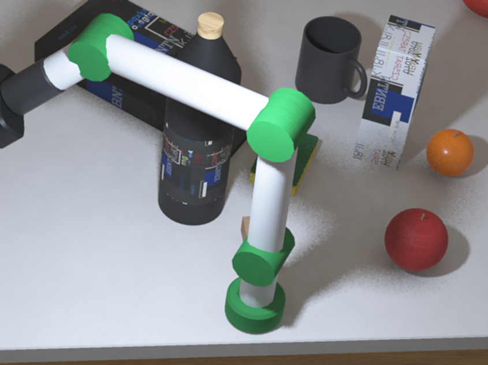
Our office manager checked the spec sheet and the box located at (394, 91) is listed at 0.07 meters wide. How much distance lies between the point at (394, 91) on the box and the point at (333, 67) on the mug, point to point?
I get 0.15 meters.

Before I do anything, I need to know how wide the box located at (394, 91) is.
I'll go with the given 0.07 meters.

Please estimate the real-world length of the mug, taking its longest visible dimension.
0.13 meters end to end.

